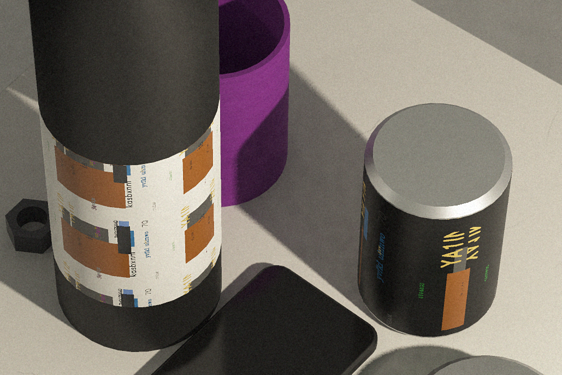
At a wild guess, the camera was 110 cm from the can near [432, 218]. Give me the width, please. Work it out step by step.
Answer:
Depth ≈ 126.8 cm
Edges: (361, 211), (504, 229)
Size in the image = √((504 - 361)² + (229 - 211)²) = 144 px
Focal length ≈ 2510 px
Actual size = depth × size in the image / focal length = 126.8 × 144 / 2510 = 7.3 cm
